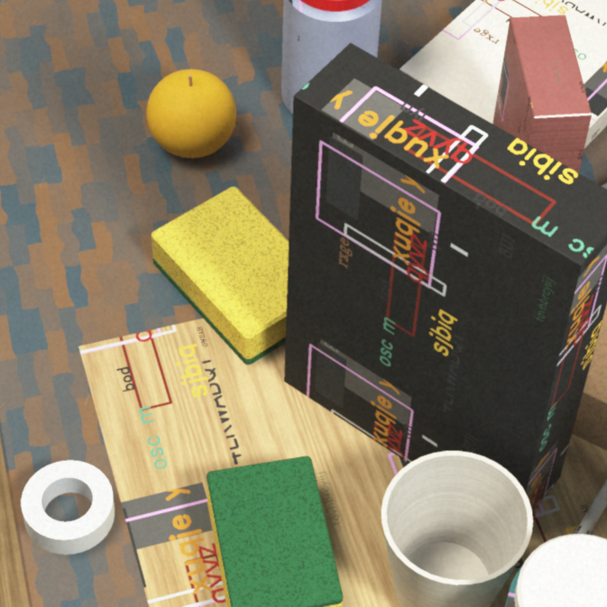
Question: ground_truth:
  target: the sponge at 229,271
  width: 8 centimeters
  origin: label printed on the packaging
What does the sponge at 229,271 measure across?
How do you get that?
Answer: True size ≈ 8.0 cm, as given
So the width is 8.0 cm.
